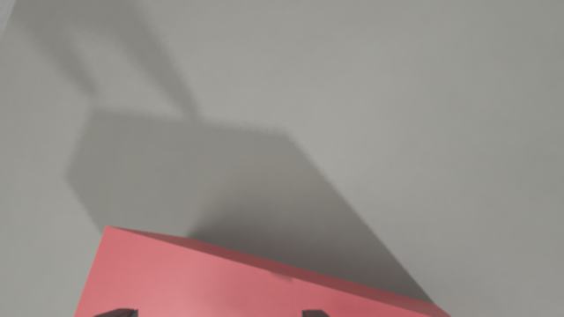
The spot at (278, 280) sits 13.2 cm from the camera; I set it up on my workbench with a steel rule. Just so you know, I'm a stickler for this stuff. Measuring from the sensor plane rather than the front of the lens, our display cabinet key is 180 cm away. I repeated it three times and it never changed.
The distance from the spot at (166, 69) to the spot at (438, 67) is 20.4 cm.
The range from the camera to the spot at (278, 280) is 13.2 cm.
